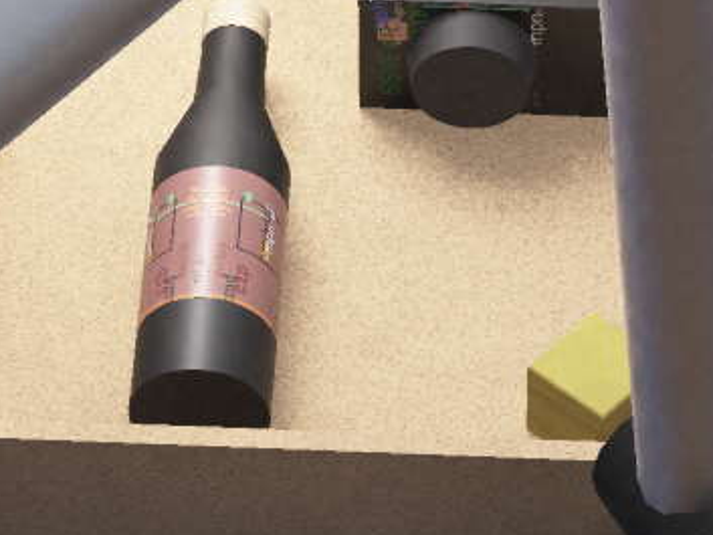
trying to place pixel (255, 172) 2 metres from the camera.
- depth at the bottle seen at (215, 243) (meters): 2.5
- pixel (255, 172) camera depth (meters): 2.54
